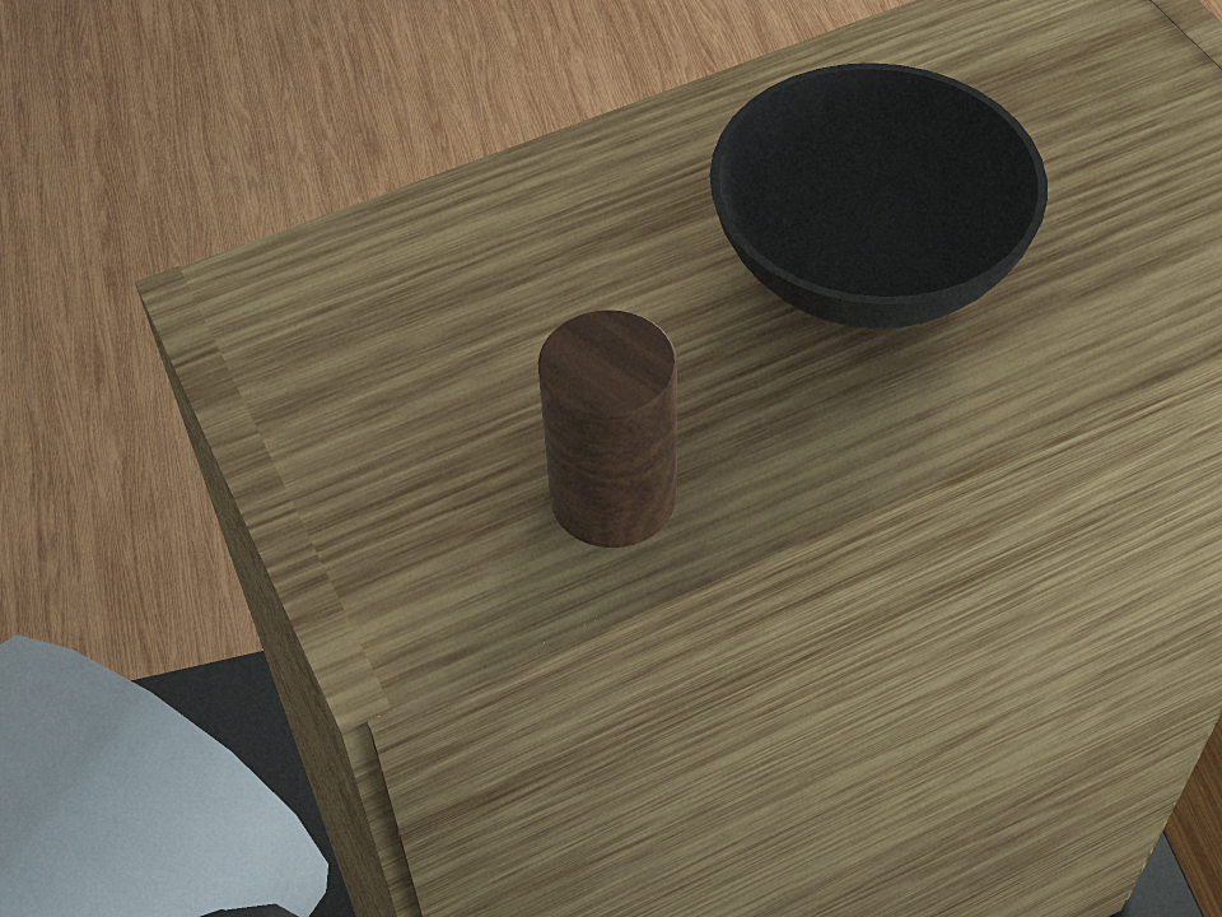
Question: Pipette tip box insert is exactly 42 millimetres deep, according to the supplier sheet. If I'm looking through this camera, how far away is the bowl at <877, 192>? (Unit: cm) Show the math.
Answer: True span ≈ 10.5 cm
Edges: (712, 195), (1046, 195)
Apparent span = 1046 − 712 = 334 px
Focal length ≈ 1850 px
Distance from the camera = focal length × true span ÷ apparent span = 1850 × 10.5 ÷ 334 = 58.2 cm
